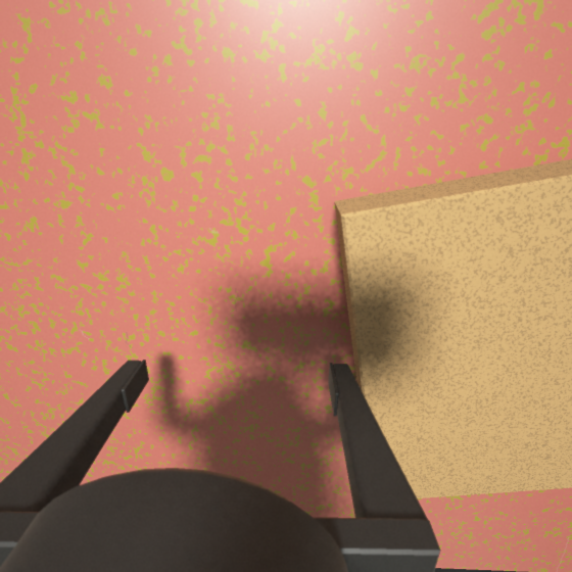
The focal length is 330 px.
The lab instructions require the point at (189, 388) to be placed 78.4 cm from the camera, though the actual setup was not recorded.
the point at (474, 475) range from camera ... 12.6 cm.
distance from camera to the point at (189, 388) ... 14.5 cm.
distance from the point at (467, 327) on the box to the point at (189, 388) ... 11.2 cm.
